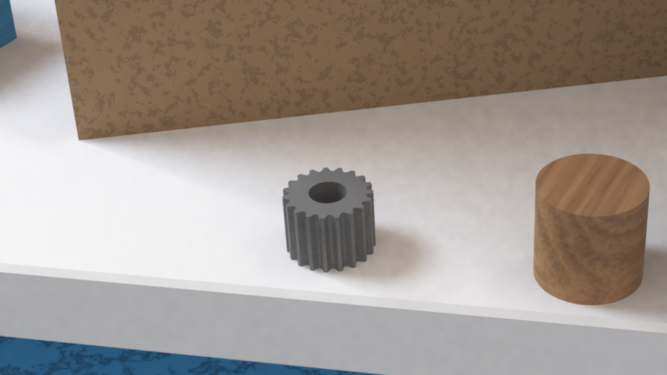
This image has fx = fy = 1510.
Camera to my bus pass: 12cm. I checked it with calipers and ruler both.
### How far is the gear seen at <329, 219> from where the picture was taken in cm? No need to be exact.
about 45cm

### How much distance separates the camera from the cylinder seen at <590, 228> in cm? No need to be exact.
about 42cm

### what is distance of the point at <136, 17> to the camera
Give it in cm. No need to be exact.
about 51cm

